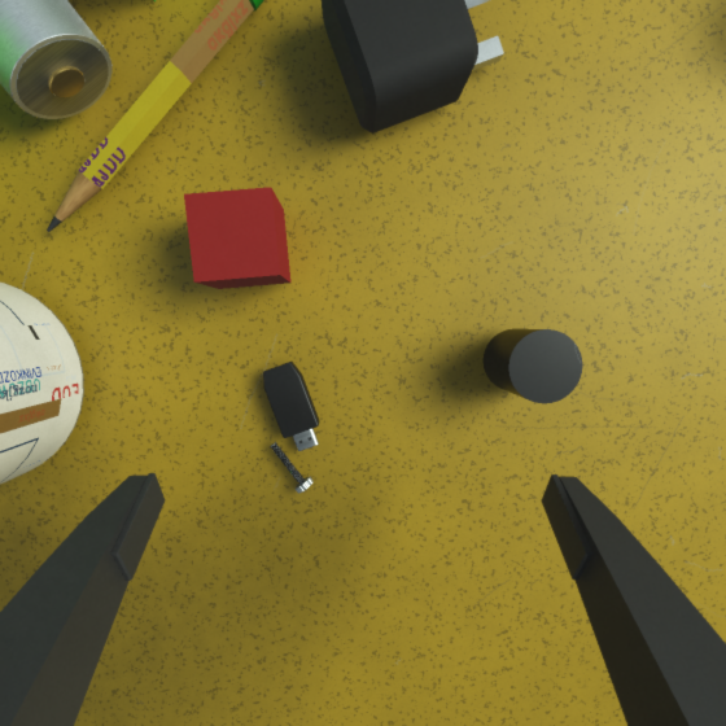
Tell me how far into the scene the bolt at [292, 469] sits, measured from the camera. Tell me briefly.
Somewhere near 171 mm.

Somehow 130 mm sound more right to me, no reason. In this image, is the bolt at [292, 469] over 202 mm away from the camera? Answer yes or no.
No.

